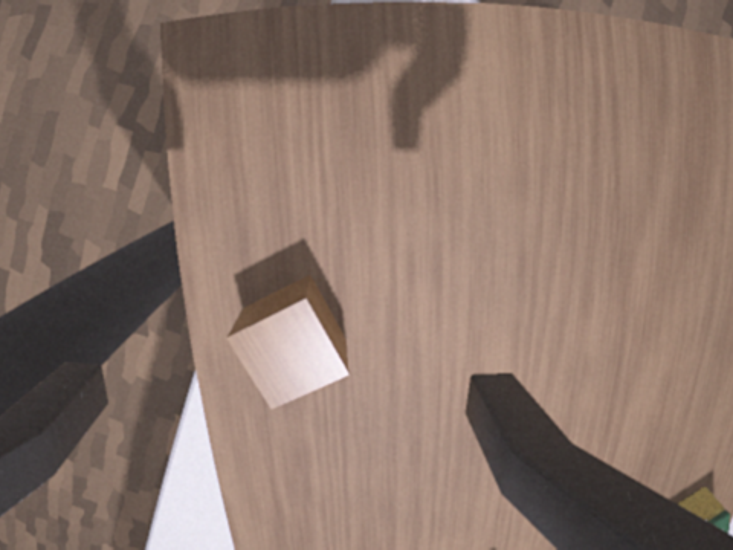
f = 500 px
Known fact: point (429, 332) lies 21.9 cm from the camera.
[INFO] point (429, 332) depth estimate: 21.9 cm
